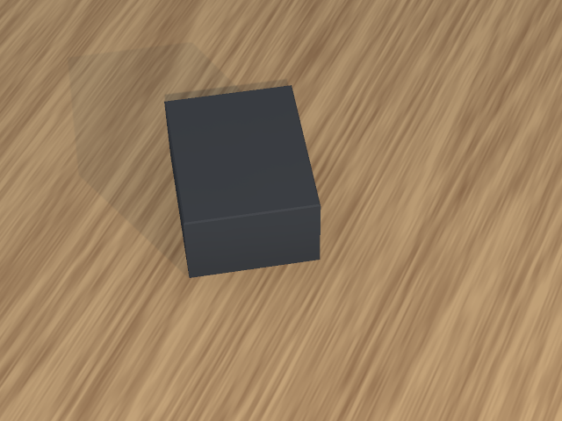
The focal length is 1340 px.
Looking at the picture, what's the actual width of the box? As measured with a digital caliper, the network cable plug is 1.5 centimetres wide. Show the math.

Depth ≈ 67.9 cm
Opposite edges: (176, 189), (311, 170)
Size in the image = √((311 - 176)² + (189 - 170)²) = 136 px
Actual size = depth × size in the image / focal length = 67.9 × 136 / 1340 = 6.9 cm
